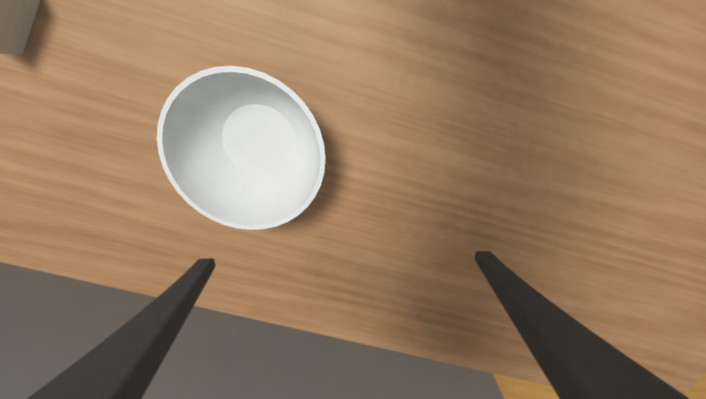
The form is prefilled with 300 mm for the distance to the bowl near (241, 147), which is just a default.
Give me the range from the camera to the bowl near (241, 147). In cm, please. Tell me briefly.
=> Approximately 22.5cm.
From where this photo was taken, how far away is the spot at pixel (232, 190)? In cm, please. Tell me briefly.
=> 22.6cm.
